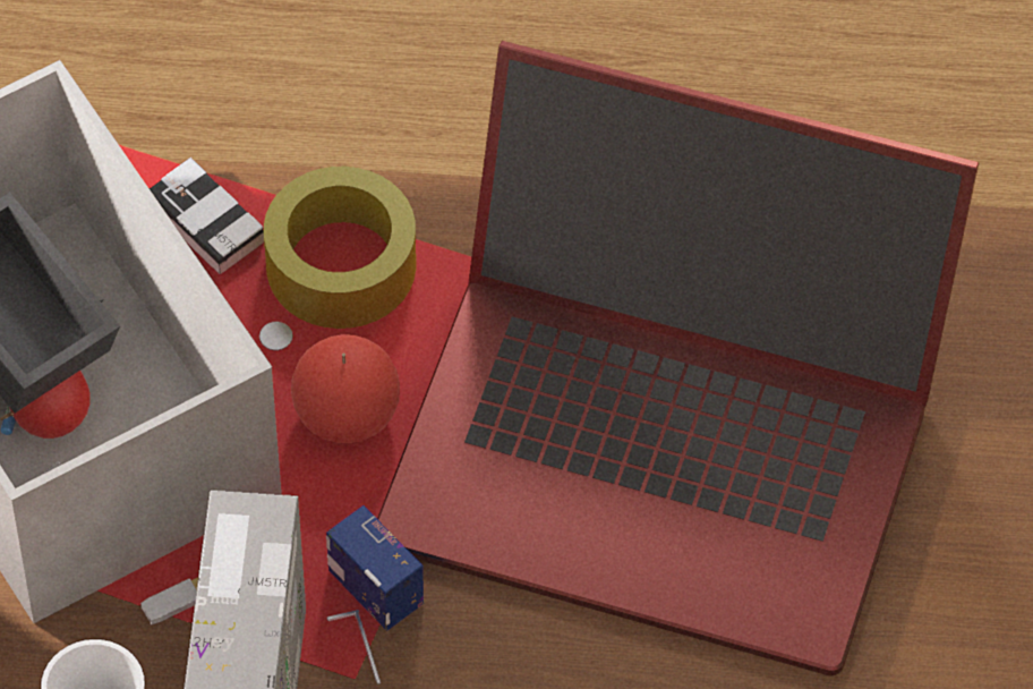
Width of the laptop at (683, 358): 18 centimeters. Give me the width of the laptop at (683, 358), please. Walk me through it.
Real size = 18.0 cm (from the question)
No estimate is needed, so the answer is 18.0 cm.
